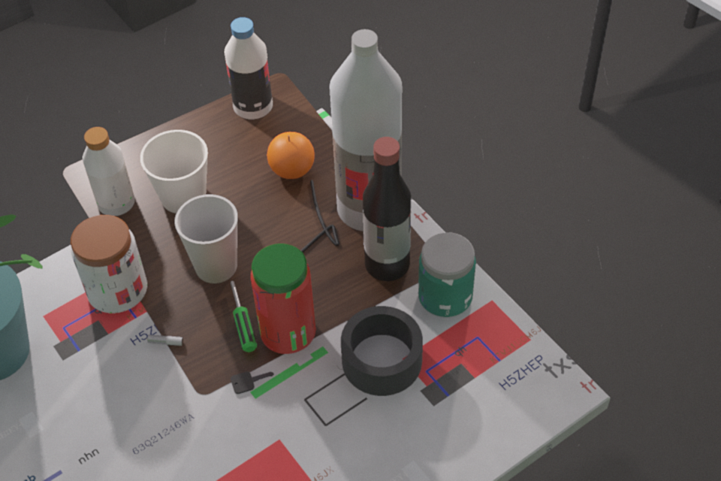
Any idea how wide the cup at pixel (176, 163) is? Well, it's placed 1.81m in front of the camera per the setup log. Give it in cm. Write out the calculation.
Distance from the camera ~ 181.0 cm (your figure)
Edge pixels: (151, 182), (207, 152)
Apparent span = sqrt((207 - 151)**2 + (182 - 152)**2) = 64 px
Focal length ~ 1150 px
Actual span = distance from the camera * apparent span / focal length = 181.0 * 64 / 1150 = 10.1 cm
